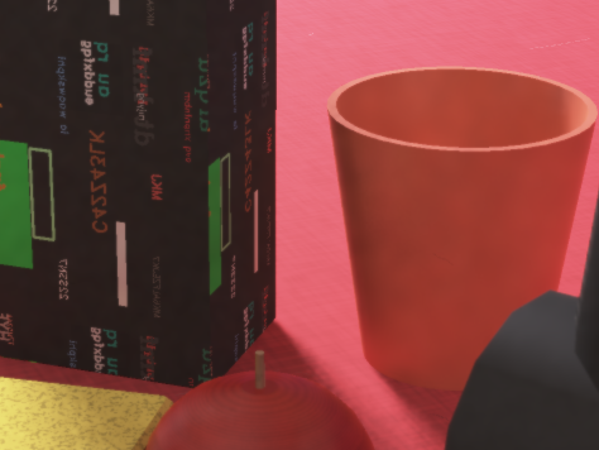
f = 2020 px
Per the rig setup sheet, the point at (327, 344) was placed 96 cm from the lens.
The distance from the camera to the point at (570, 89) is 93.4 cm.
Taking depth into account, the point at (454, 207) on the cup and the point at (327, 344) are 12.4 cm apart.
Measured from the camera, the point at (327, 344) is 96 cm away.
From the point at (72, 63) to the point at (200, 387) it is 19.6 cm.
